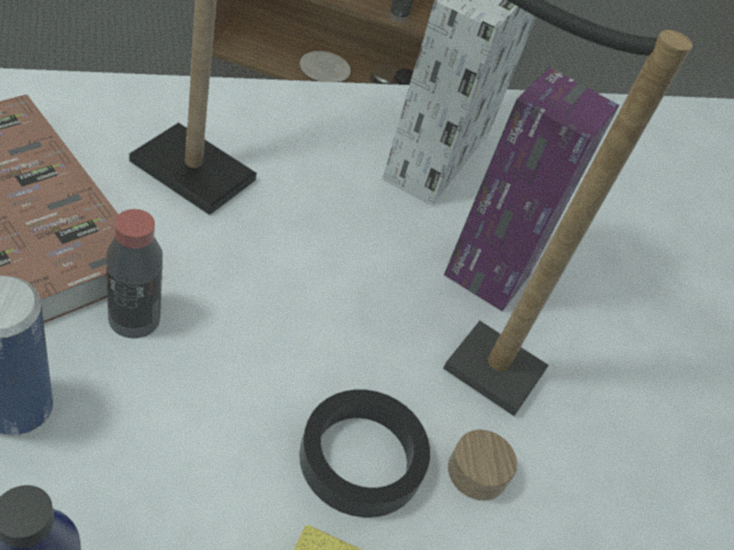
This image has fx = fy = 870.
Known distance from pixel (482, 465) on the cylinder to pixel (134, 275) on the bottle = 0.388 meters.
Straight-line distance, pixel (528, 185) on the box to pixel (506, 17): 0.197 meters.
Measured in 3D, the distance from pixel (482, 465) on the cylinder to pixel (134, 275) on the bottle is 0.388 meters.
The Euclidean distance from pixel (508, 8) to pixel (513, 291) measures 0.323 meters.
